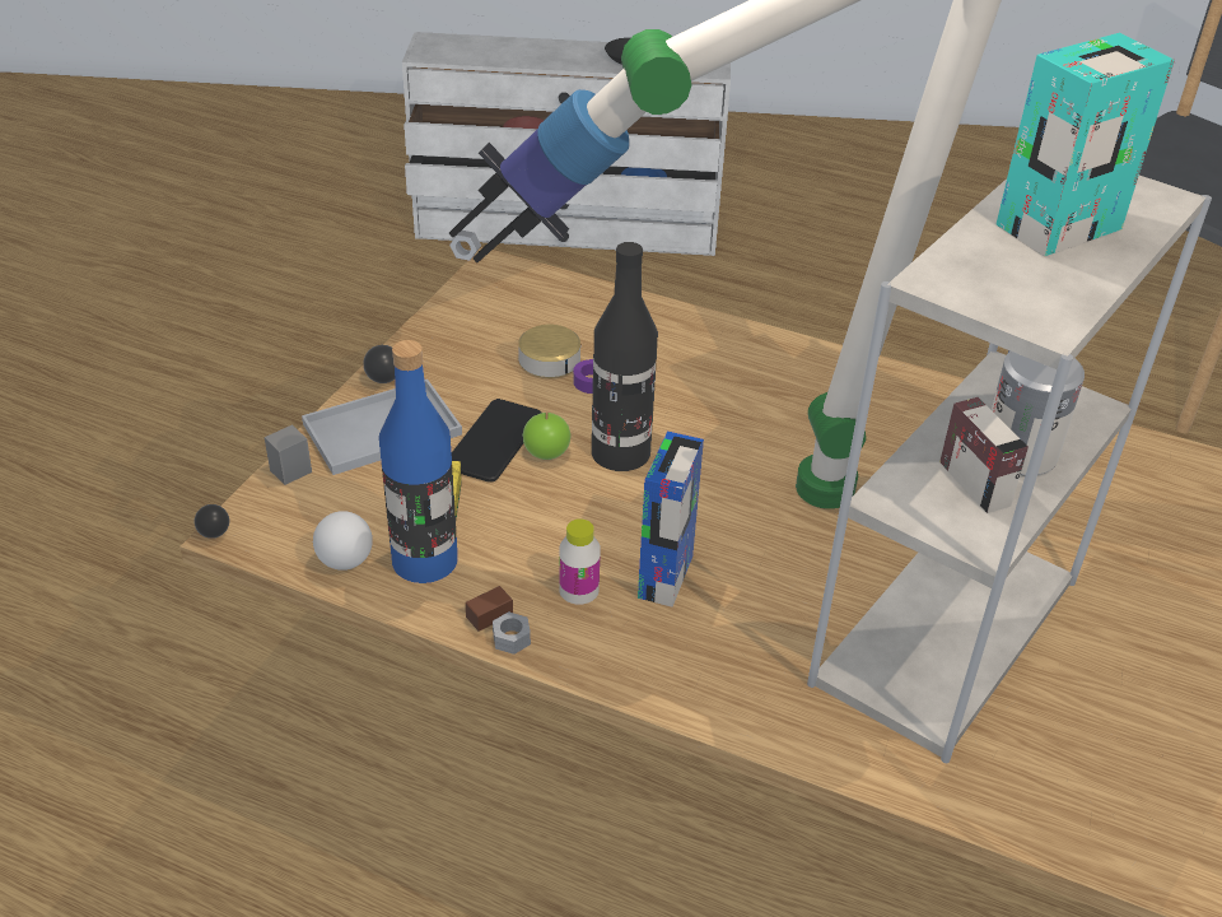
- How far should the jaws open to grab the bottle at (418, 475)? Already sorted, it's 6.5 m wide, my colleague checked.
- I think there's been a mix-up: it looks like 0.07 m, not 6.5 m.
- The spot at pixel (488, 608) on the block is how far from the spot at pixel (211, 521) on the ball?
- approximately 0.35 m
